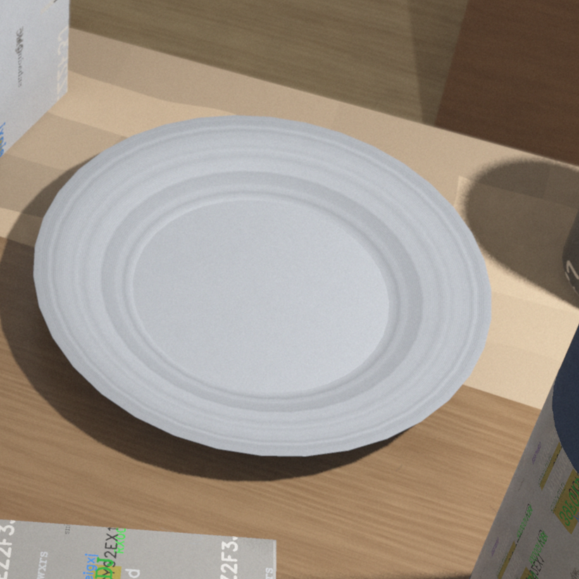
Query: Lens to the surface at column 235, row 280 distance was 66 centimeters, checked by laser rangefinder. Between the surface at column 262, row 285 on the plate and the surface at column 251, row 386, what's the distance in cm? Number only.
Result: 6
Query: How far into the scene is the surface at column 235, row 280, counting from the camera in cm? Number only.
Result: 66
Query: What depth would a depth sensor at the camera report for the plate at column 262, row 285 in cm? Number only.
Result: 66
